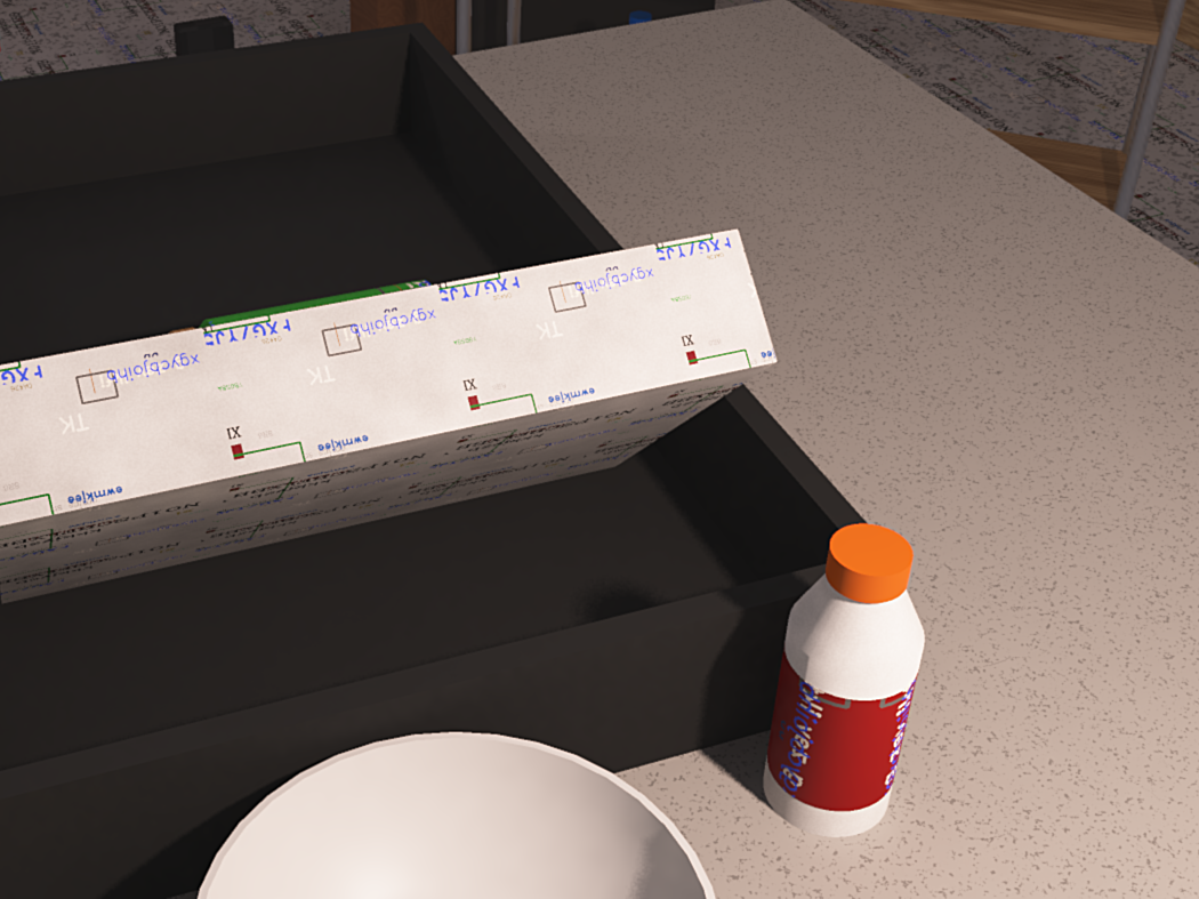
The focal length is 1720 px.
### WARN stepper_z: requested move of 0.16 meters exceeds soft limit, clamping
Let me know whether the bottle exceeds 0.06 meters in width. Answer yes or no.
No

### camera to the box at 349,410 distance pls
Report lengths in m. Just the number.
0.639

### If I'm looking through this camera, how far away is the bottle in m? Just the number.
0.635

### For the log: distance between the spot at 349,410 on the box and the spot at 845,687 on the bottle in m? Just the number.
0.21

